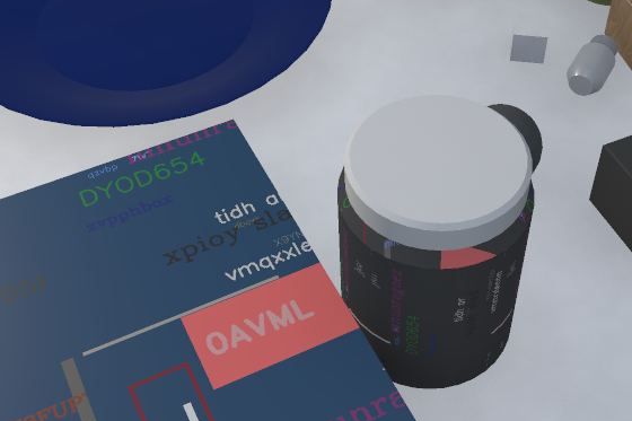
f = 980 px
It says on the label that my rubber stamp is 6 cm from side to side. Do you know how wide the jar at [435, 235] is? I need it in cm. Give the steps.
Depth ≈ 38.0 cm
Endpoints: (340, 242), (526, 242)
Apparent size = 526 - 340 = 186 px
True size = depth · apparent size / focal length = 38.0 · 186 / 980 = 7.2 cm
